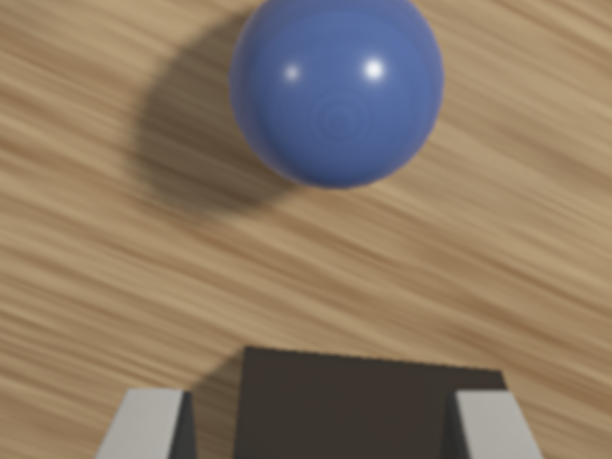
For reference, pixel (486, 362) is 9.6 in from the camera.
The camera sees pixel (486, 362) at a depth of 9.6 in.
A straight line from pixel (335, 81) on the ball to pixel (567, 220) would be 3.7 in long.
